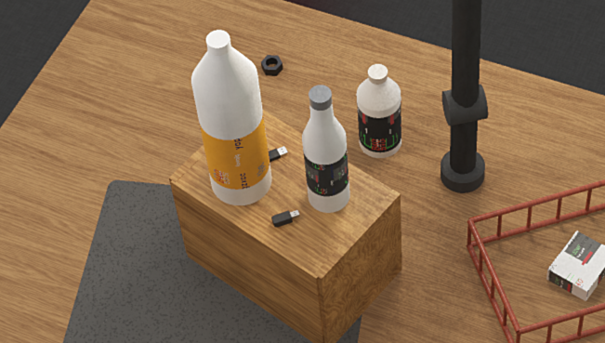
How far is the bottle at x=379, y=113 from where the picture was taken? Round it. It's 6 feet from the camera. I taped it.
6 feet
